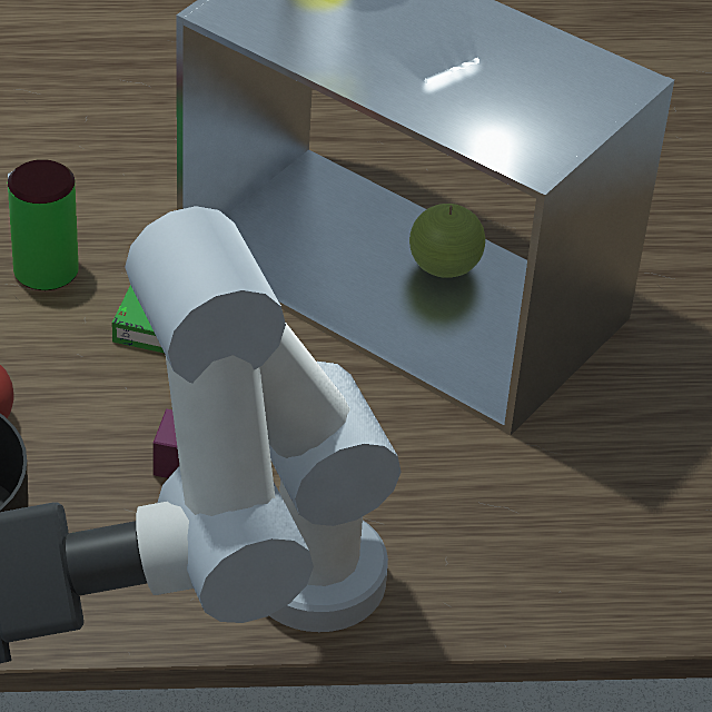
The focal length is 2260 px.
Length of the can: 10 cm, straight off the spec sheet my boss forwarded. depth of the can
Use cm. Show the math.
Actual size ≈ 10.0 cm (as stated)
Edge pixels: (40, 159), (45, 289)
Apparent size = √((45 − 40)² + (289 − 159)²) = 130 px
Distance = focal length × actual size / apparent size = 2260 × 10.0 / 130 = 173.8 cm
